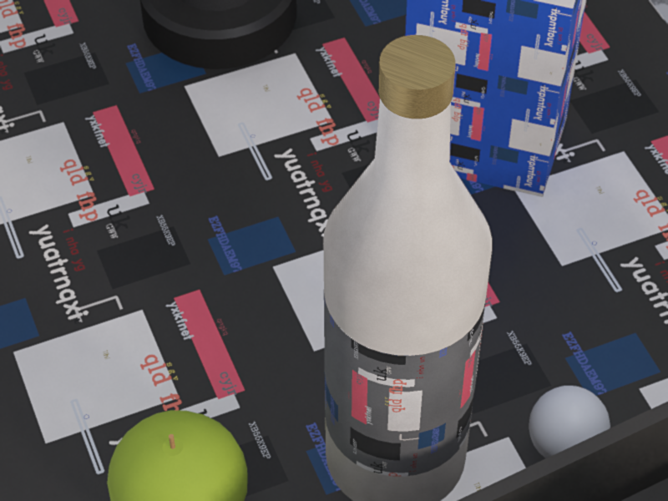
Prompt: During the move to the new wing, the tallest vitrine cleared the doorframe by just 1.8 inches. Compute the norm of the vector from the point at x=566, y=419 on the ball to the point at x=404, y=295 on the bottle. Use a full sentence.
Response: A straight line from the point at x=566, y=419 on the ball to the point at x=404, y=295 on the bottle would be 7 inches long.

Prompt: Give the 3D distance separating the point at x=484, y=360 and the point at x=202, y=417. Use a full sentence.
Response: The Euclidean distance from the point at x=484, y=360 to the point at x=202, y=417 measures 7 inches.

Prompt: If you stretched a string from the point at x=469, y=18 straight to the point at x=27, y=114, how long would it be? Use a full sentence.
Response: Between the point at x=469, y=18 and the point at x=27, y=114, the distance is 12 inches.

